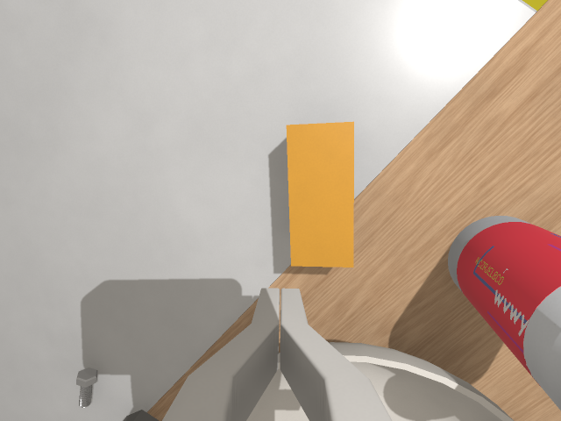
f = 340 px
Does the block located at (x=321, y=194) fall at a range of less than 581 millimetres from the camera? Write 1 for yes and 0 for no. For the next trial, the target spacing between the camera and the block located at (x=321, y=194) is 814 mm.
1
